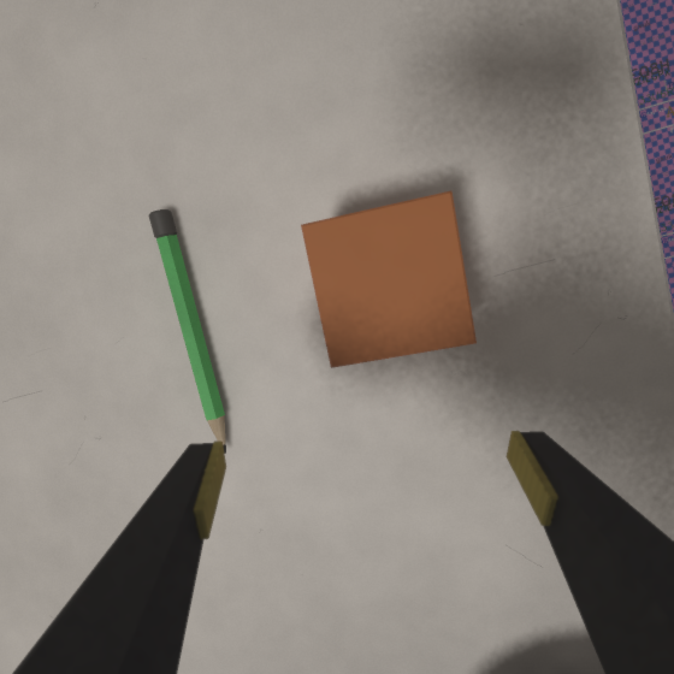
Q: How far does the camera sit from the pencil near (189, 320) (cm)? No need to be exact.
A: 20
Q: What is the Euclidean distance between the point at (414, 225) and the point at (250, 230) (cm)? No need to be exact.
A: 8
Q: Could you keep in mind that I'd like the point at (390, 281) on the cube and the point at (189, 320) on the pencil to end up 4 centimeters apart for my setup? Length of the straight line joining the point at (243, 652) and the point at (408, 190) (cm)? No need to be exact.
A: 24
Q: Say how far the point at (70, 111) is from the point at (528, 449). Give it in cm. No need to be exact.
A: 22
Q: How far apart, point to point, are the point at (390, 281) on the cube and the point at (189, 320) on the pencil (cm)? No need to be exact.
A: 10
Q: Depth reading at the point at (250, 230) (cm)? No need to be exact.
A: 20
